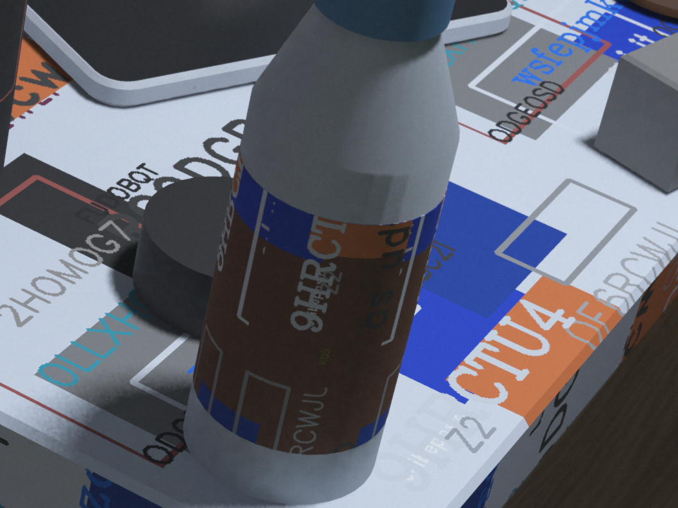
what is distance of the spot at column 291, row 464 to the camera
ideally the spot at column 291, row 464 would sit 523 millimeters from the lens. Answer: 581 millimeters
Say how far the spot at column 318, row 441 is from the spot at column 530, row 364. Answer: 93 millimeters
